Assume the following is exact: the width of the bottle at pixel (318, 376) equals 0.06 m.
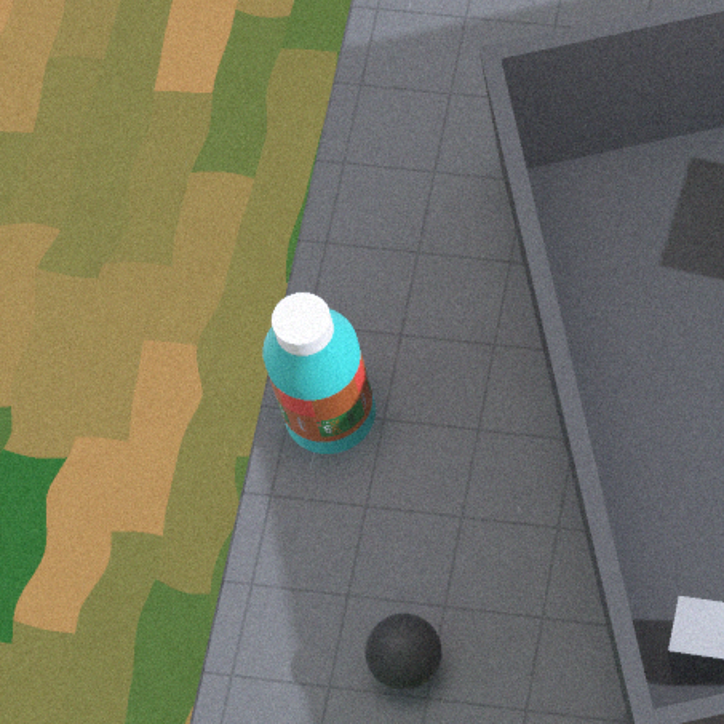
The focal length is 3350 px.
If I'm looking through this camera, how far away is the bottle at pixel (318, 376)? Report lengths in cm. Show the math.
Physical span = 6.0 cm, as given
Edge pixels: (274, 387), (362, 358)
Apparent span = √((362 - 274)² + (387 - 358)²) = 93 px
Distance = focal length · physical span / apparent span = 3350 · 6.0 / 93 = 216.1 cm
